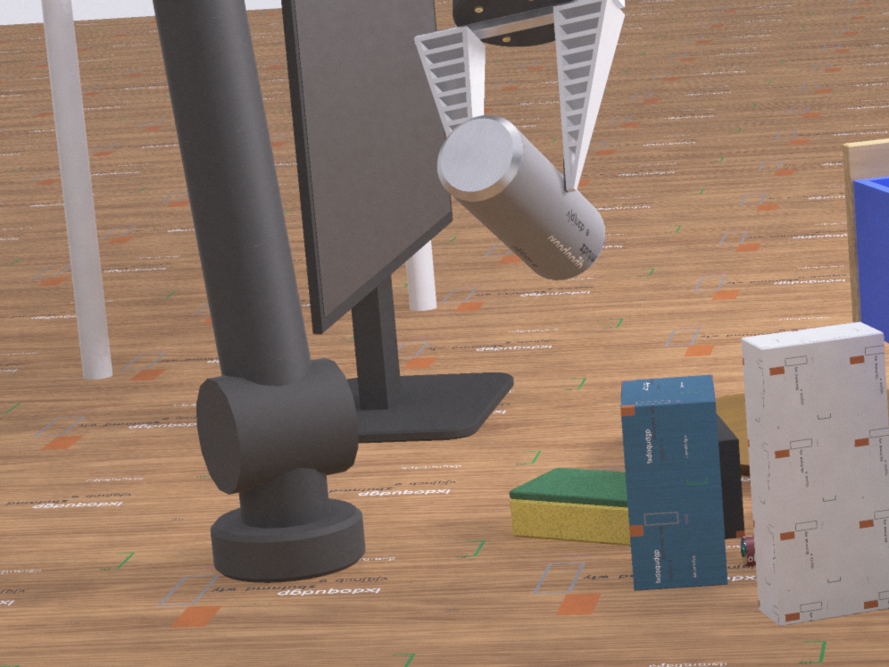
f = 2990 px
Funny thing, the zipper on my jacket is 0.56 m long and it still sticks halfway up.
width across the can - 0.05 m
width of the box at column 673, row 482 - 0.06 m
